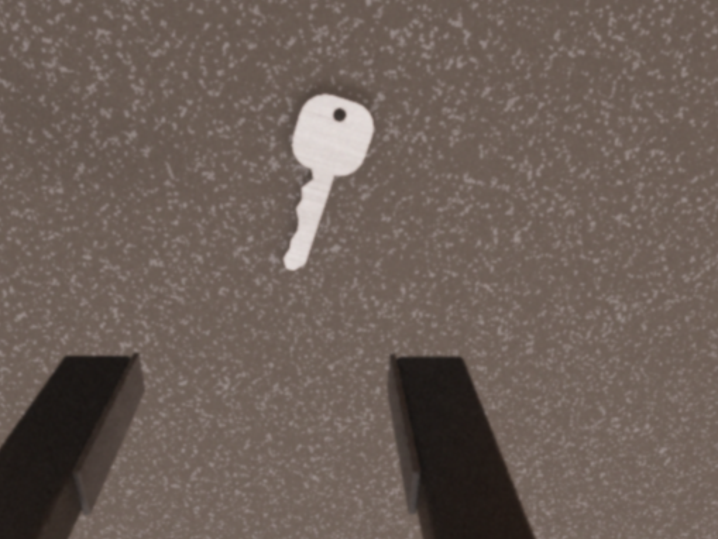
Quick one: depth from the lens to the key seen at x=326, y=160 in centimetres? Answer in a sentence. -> The key seen at x=326, y=160 is at a depth of 16 cm.
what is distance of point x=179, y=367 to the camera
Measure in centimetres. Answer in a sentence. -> The distance between the lens and point x=179, y=367 is 19 cm.
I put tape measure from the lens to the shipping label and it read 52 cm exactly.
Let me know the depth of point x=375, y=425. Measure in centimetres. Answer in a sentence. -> Point x=375, y=425 has a depth from the camera of 21 cm.
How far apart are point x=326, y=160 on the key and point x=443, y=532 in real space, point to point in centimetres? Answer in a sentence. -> The 3D distance between point x=326, y=160 on the key and point x=443, y=532 comes to 11 cm.
